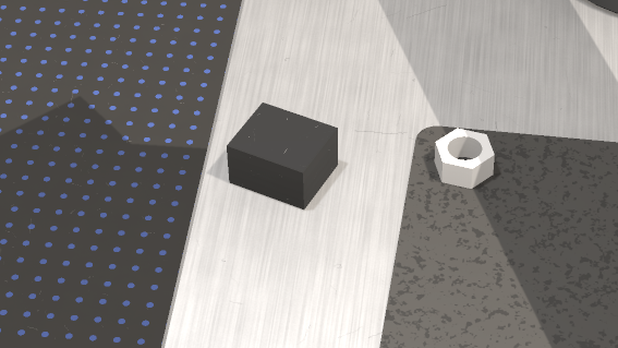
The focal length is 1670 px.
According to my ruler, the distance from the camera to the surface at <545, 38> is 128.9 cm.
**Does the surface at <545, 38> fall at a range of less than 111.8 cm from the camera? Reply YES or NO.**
NO

